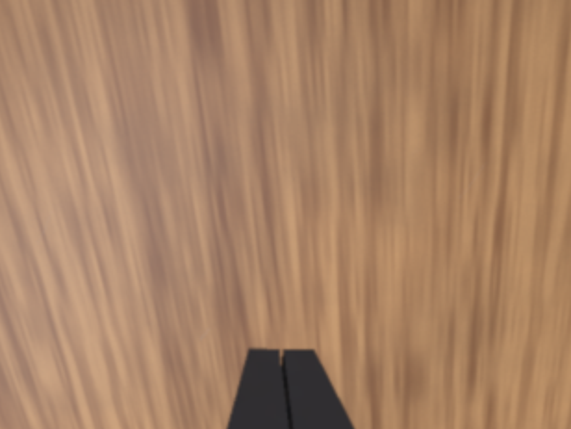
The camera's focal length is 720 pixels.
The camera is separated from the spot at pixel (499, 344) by 0.298 metres.
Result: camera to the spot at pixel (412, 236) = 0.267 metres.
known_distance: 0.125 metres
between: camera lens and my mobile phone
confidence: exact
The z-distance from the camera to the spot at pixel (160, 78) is 0.226 metres.
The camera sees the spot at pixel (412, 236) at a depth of 0.267 metres.
